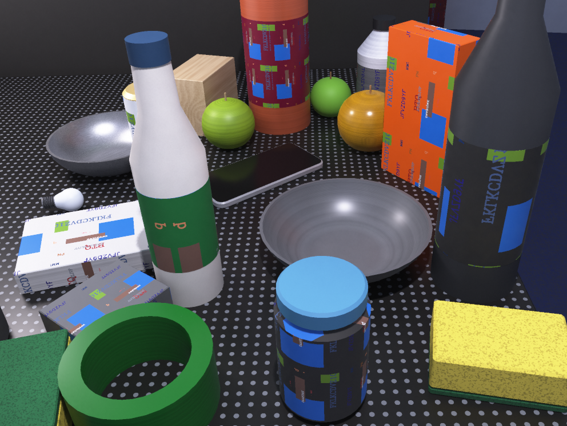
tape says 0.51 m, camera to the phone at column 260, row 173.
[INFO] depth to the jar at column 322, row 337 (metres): 0.261
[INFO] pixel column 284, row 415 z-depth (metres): 0.303
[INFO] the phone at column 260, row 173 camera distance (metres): 0.51
